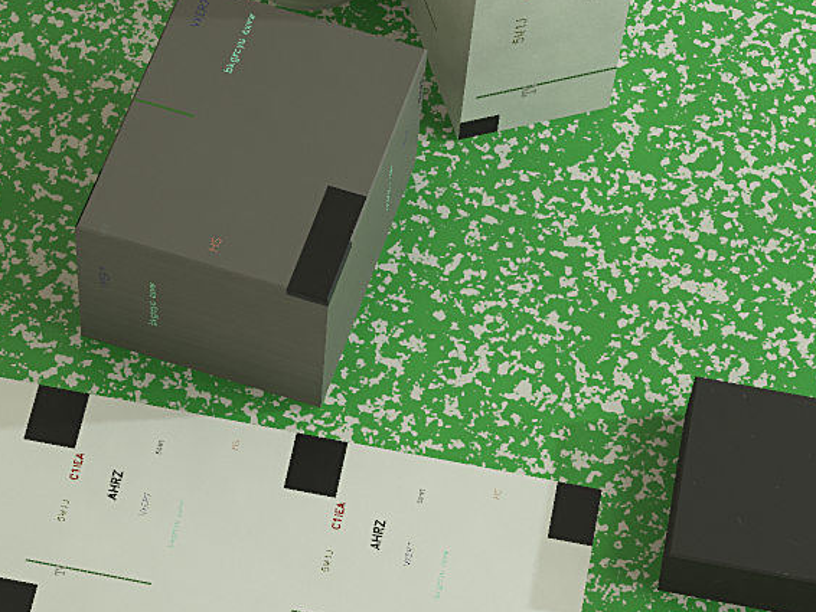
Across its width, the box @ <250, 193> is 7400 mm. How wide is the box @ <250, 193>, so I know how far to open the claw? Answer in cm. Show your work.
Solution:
7400 mm can't be right, so I'll go by the picture.
Depth ≈ 103.7 cm
Edges: (109, 149), (387, 232)
Apparent size = √((387 - 109)² + (232 - 149)²) = 290 px
Focal length ≈ 3090 px
Real size = depth × apparent size / focal length = 103.7 × 290 / 3090 = 9.7 cm
